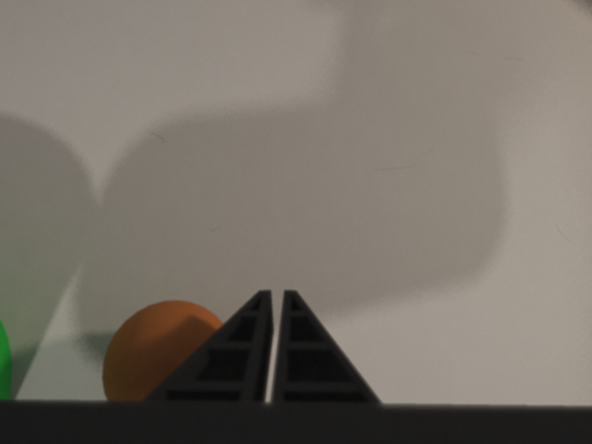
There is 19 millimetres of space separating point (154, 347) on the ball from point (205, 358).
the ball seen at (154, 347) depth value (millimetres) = 83
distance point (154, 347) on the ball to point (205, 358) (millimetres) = 19
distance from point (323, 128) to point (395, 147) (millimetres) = 32
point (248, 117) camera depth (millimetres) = 159
